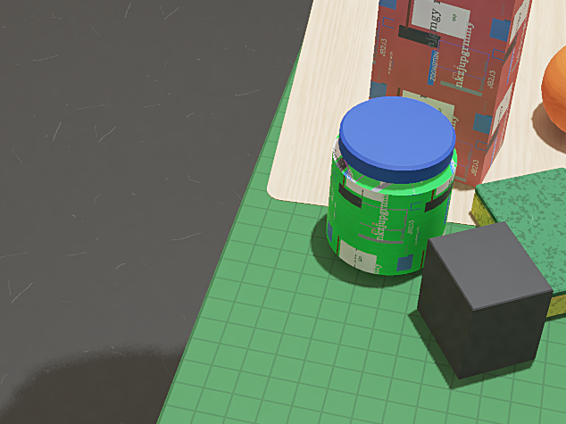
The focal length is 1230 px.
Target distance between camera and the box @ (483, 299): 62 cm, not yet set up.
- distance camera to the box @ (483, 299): 74 cm
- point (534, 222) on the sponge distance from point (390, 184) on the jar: 13 cm
